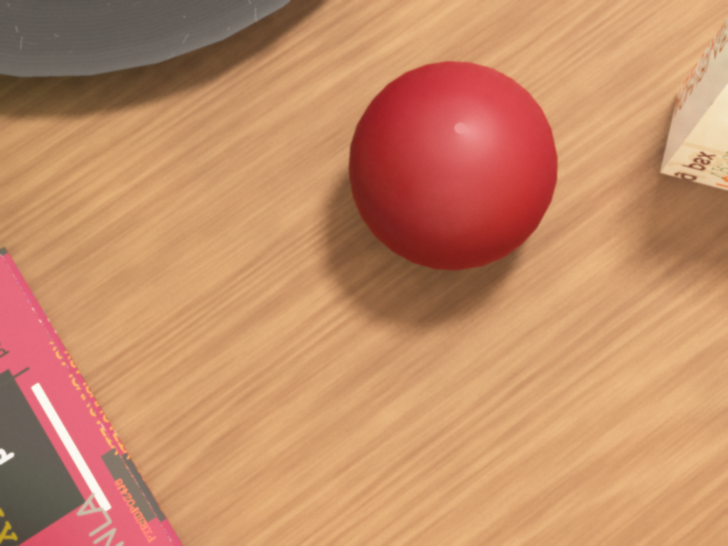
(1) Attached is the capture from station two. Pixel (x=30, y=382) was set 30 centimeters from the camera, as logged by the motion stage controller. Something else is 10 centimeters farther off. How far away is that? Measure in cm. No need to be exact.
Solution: 40
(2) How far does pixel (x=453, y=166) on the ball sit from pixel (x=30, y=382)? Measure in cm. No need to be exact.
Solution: 13
